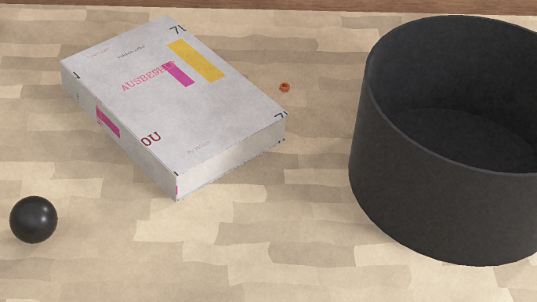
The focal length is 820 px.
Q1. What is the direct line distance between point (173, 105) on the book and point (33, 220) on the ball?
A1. 17.9 cm

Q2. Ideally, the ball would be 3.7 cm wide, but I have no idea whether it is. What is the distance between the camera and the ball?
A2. 66.5 cm

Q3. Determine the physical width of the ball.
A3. 3.8 cm

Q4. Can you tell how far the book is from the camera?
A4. 77 cm

